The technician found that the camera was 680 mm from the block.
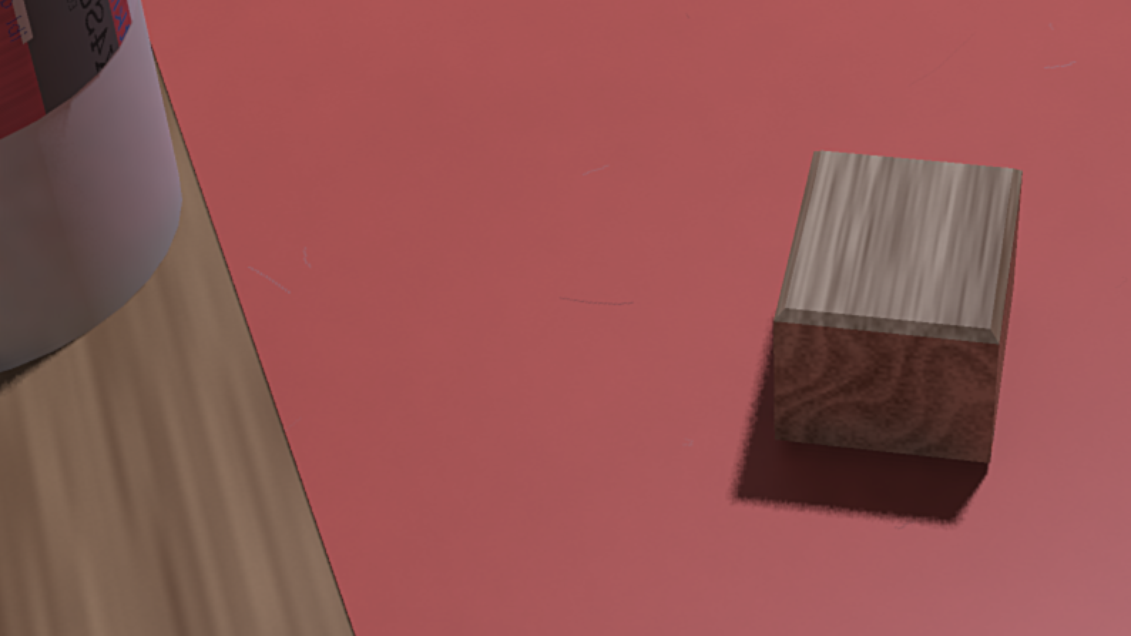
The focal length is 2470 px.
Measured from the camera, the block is 680 mm away.
